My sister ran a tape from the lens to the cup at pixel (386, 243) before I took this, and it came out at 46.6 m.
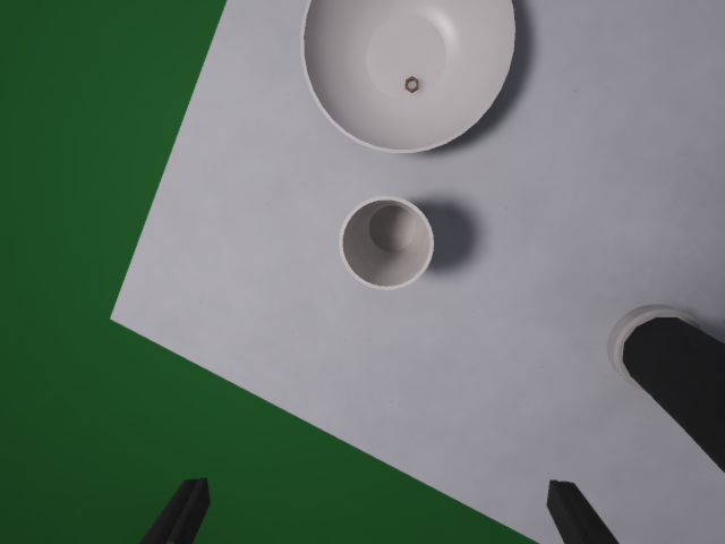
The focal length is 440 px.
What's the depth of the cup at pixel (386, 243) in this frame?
About 46.6 cm, going by the photo. Is 46.6 m a typo?

